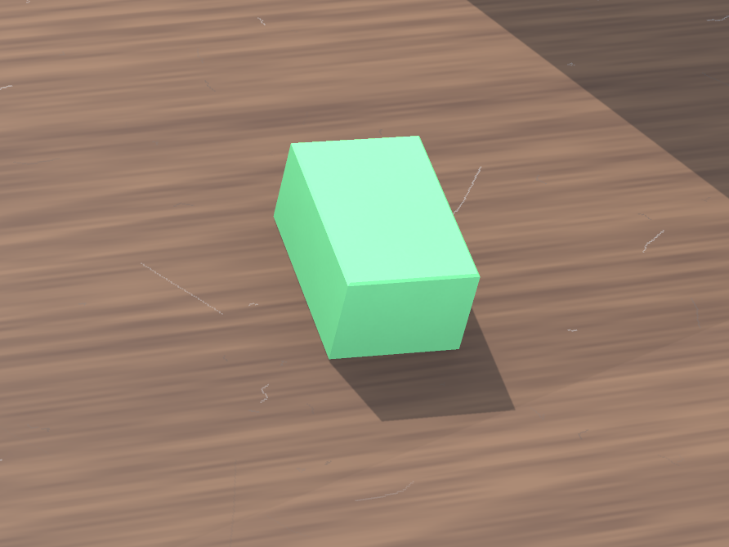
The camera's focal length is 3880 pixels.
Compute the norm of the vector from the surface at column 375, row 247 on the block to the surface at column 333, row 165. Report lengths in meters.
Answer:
0.026
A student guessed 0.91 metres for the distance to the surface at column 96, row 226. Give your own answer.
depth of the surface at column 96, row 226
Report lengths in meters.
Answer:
0.857
